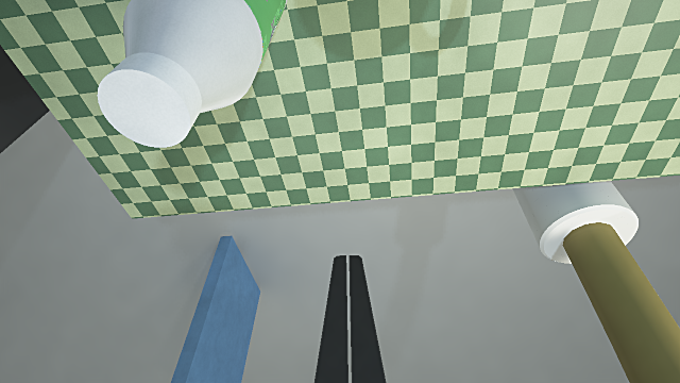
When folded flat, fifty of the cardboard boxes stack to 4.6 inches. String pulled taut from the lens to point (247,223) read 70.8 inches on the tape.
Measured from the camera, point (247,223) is 70.8 inches away.
